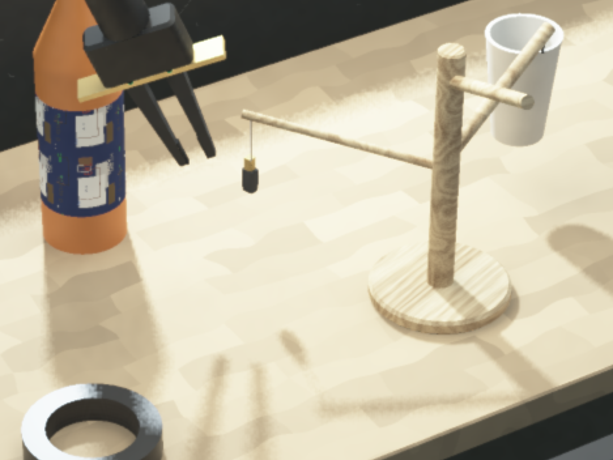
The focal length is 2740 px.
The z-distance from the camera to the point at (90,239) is 7.9 ft.
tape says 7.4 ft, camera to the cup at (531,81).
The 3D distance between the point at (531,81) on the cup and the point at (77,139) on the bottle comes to 1.2 ft.
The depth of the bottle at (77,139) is 7.3 ft.
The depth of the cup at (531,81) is 7.4 ft.
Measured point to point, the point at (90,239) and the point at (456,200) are 1 ft apart.
